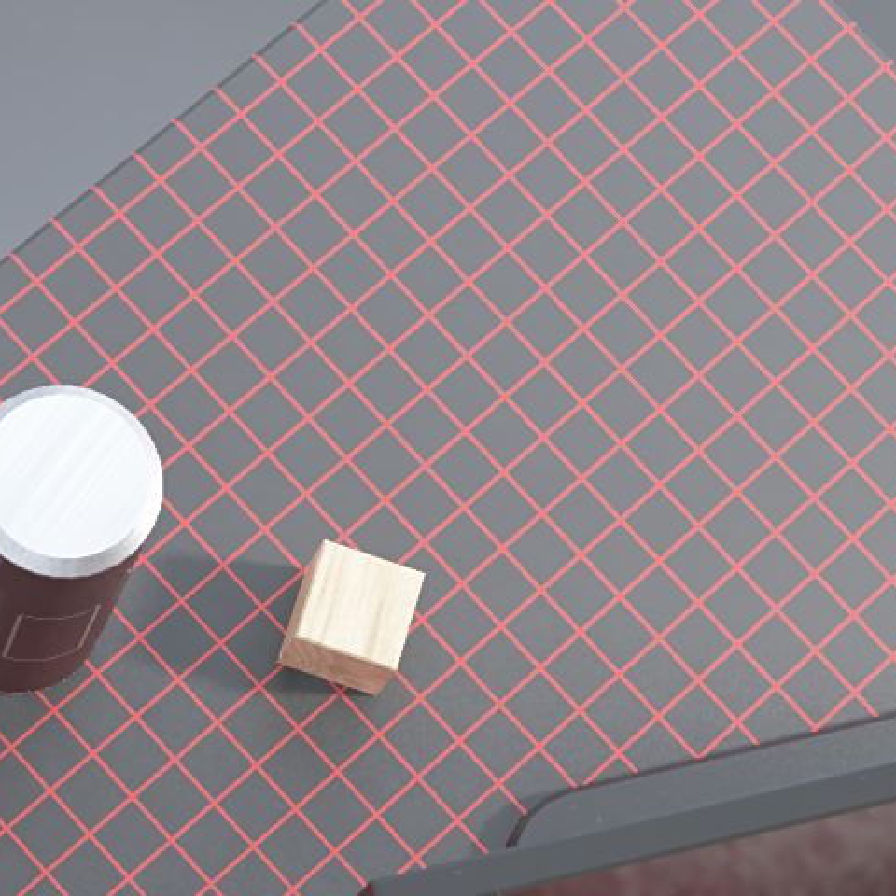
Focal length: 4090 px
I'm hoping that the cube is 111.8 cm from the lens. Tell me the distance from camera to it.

118.3 cm

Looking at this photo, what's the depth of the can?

107.1 cm

